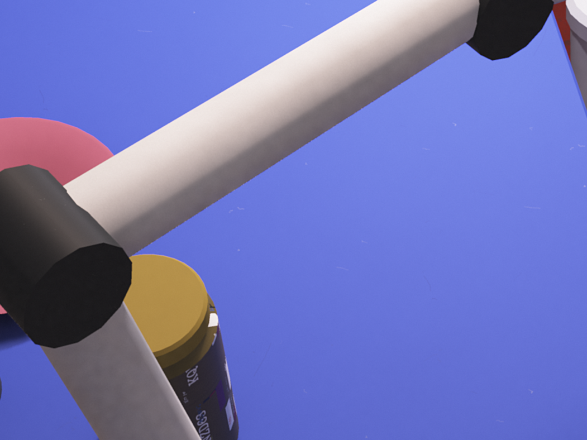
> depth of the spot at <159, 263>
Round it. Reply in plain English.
1.25 m or so.
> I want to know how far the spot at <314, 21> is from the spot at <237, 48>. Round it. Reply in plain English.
Around 0.06 m.
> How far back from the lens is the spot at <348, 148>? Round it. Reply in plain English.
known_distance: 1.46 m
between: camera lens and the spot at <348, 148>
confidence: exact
The depth is 1.46 m.
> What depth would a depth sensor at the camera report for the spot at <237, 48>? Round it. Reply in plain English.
The depth is 1.53 m.
